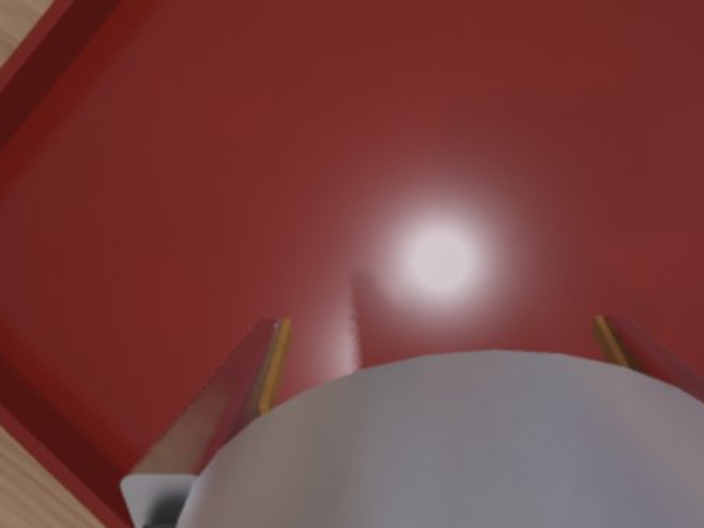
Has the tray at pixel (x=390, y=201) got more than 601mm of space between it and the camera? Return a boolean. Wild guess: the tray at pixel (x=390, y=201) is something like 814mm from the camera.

false

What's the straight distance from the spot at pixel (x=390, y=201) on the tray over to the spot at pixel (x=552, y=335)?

74mm

